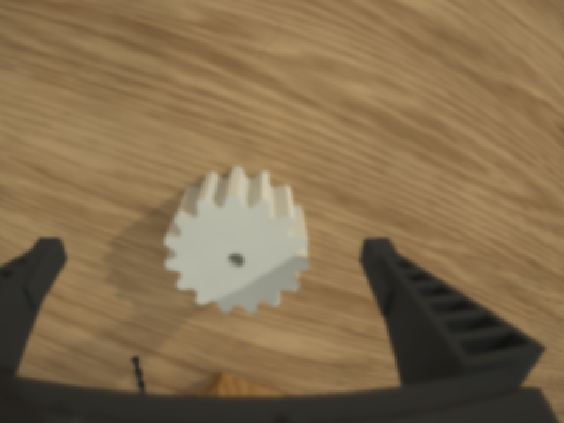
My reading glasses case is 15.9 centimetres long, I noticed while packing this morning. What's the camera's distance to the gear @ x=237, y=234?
12.2 centimetres
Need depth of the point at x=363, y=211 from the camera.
14.6 centimetres
